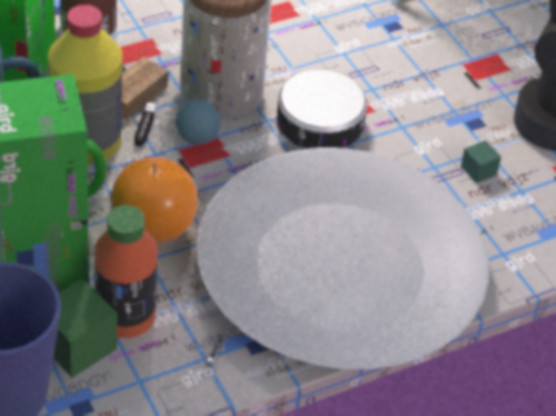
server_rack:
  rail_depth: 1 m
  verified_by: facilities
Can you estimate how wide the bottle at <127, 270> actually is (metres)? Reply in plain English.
Somewhere near 0.05 m.

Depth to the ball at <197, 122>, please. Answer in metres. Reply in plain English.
1.46 m, roughly.

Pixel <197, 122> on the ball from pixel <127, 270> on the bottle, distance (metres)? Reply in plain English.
About 0.24 m, straight-line.

